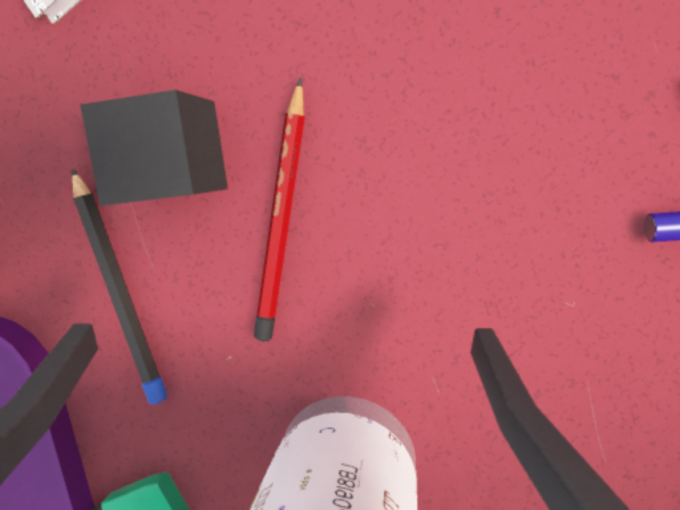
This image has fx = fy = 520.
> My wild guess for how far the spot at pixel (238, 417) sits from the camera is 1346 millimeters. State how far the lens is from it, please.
Approx. 230 millimeters.
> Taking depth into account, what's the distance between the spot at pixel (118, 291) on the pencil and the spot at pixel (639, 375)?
Approx. 213 millimeters.
